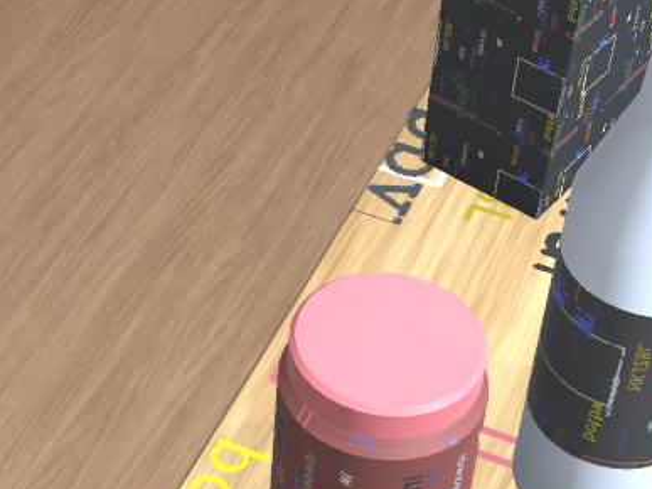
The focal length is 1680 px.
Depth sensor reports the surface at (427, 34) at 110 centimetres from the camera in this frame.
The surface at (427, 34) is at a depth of 110 centimetres.
